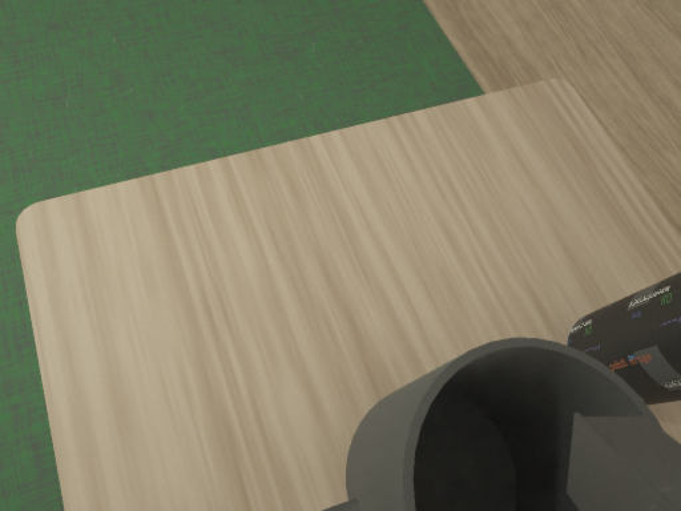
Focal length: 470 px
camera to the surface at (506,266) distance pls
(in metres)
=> ~0.28 m
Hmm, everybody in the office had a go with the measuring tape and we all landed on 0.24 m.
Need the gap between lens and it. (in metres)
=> 0.24 m
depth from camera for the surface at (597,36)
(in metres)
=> ~1.35 m
